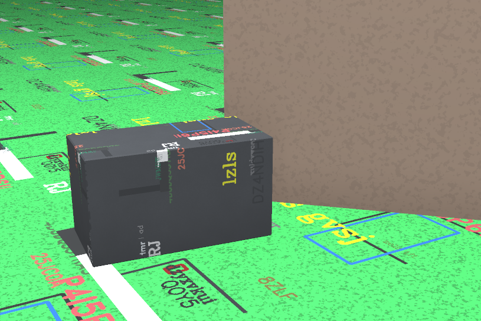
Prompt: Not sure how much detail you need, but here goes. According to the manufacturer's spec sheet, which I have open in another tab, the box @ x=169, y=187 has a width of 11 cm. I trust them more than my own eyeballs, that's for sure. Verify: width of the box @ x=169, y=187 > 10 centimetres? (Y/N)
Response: Y

